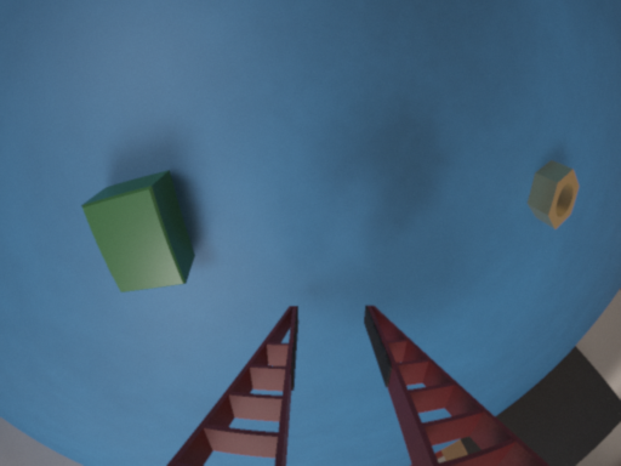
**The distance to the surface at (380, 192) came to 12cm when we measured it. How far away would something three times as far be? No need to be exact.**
36cm.

